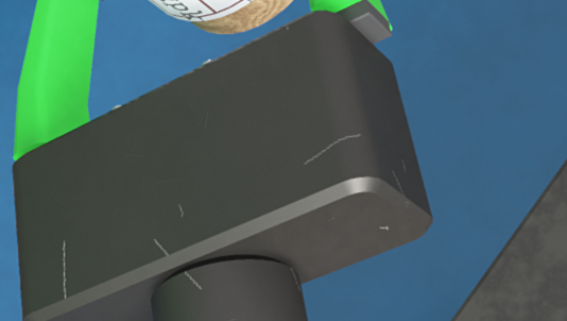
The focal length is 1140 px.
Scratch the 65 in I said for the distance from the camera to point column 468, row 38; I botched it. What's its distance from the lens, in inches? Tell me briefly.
Point column 468, row 38 is at a depth of 55.2 in.
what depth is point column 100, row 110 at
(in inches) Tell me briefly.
Seen from the camera, point column 100, row 110 lies at a depth of 54.1 in.
